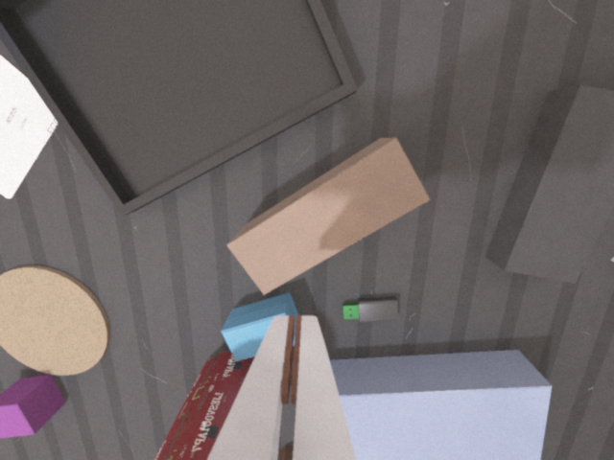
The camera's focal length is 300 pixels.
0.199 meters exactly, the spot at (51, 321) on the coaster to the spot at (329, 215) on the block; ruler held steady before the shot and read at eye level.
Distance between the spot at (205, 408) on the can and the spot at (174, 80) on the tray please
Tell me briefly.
It comes to 0.166 meters.
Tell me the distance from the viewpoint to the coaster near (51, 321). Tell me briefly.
Depth: 0.194 meters.
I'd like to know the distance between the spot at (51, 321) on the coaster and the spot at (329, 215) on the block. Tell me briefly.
Straight line: 0.199 meters.
